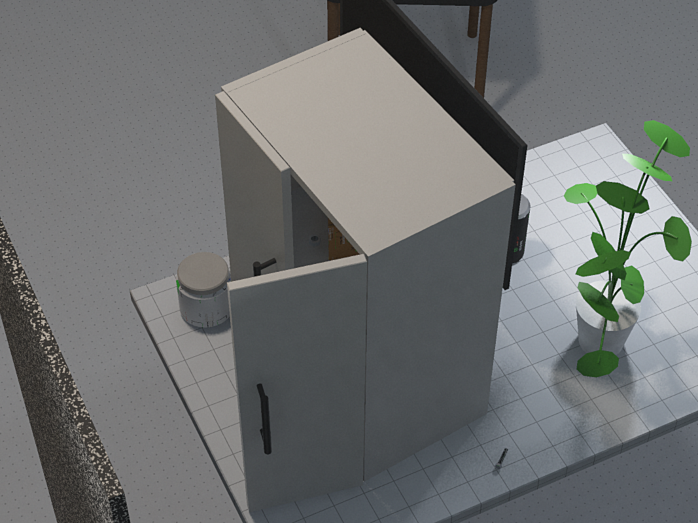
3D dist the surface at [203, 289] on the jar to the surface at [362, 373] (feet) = 1.4
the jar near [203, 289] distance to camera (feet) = 7.9
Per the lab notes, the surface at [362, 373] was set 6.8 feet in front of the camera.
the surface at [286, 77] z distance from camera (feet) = 6.9
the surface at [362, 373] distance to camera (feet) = 6.8
